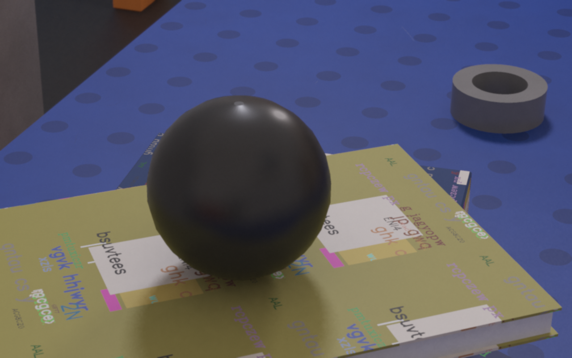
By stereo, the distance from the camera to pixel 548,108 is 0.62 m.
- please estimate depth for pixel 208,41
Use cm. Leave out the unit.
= 68.8
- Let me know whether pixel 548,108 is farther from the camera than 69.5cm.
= nope
